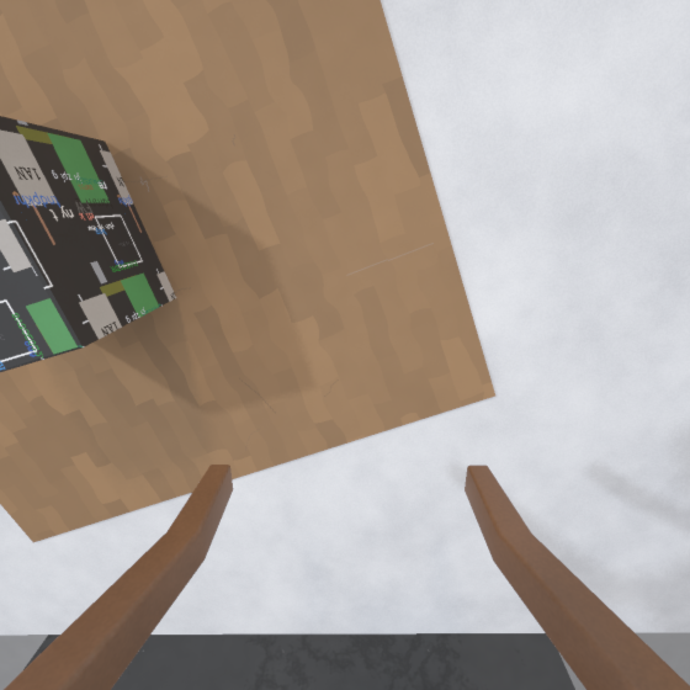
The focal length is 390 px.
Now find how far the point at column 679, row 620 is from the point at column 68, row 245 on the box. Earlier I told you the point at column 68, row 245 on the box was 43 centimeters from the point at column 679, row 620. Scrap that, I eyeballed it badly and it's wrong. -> Somewhere around 38.6 centimeters.
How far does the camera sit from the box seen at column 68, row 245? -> About 12.5 centimeters from the camera.
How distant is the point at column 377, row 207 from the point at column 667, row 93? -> My estimate is 11.8 centimeters.
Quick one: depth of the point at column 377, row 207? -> About 16.6 centimeters from the camera.
